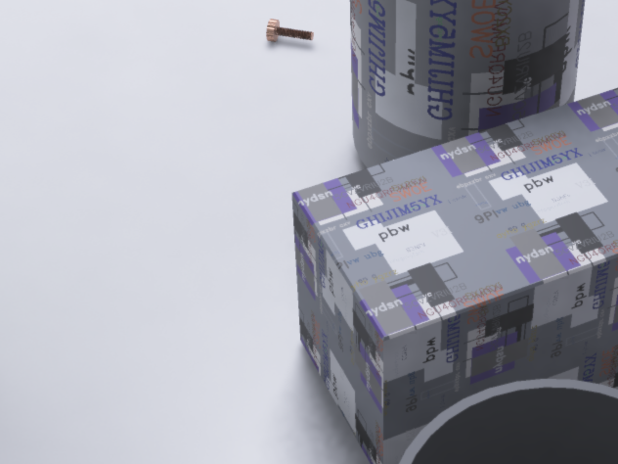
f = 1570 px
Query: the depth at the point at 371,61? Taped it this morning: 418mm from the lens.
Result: In camera coordinates, the point at 371,61 has a depth of 418mm.
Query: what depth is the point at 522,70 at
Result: The range from the camera to the point at 522,70 is 405mm.
